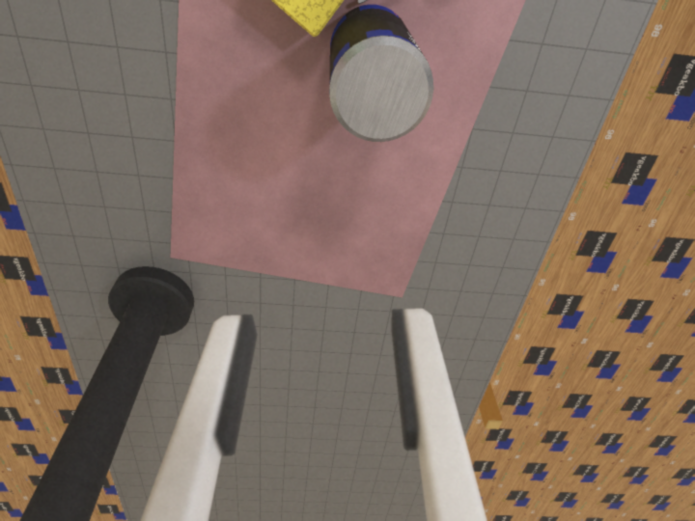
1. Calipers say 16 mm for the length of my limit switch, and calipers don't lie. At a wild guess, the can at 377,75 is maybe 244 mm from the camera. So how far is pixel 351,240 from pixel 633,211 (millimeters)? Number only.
1454
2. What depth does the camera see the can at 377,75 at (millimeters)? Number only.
291
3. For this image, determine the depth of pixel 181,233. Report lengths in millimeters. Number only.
500
